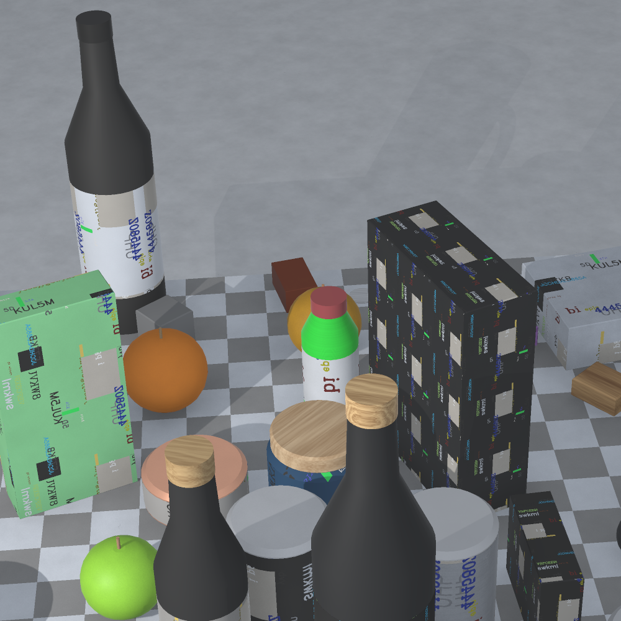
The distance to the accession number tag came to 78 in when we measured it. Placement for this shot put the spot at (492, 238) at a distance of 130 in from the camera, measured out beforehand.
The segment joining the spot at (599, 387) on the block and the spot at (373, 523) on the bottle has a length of 21 in.
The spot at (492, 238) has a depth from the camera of 130 in.
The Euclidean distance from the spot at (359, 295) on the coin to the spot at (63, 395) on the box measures 17 in.
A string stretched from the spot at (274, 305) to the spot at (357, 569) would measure 27 in.
